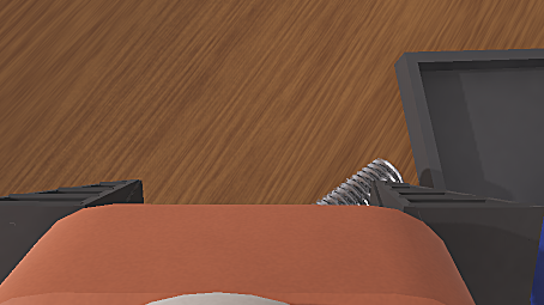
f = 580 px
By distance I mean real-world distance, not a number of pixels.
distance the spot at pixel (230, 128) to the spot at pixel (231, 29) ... 2 in
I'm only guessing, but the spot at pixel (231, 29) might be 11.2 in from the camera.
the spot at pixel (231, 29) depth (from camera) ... 11 in
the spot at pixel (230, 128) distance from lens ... 10.4 in
